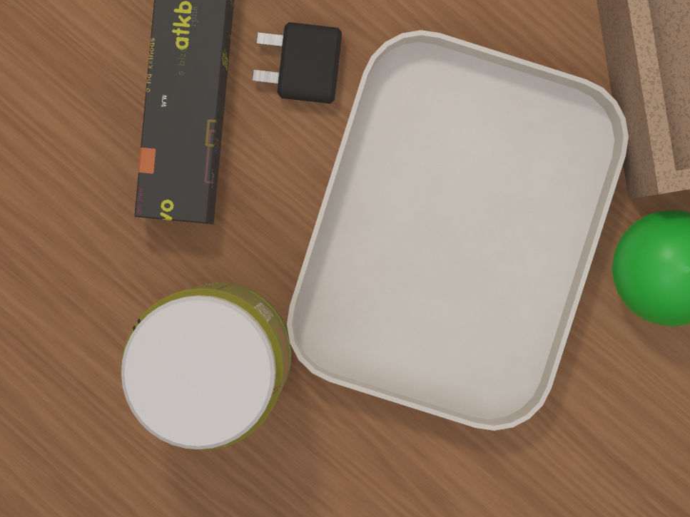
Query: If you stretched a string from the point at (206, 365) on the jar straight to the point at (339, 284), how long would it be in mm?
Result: 140
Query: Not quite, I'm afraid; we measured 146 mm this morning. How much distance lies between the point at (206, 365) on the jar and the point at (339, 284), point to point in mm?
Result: 146
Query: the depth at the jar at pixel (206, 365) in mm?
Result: 667
